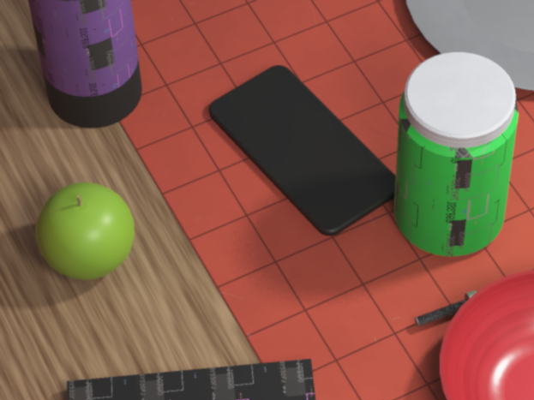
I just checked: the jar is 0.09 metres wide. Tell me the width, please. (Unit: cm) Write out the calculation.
Actual size = 9.0 cm, as given
So the width is 9.0 cm.
